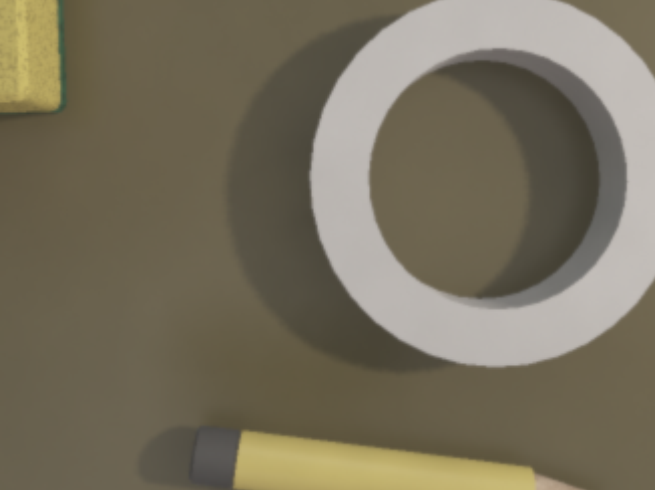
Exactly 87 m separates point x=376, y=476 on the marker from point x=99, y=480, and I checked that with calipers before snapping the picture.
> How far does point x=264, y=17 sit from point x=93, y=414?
They're about 135 mm apart.
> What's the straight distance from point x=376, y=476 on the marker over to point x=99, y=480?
About 87 mm, going by the photo. Is 87 m a typo?
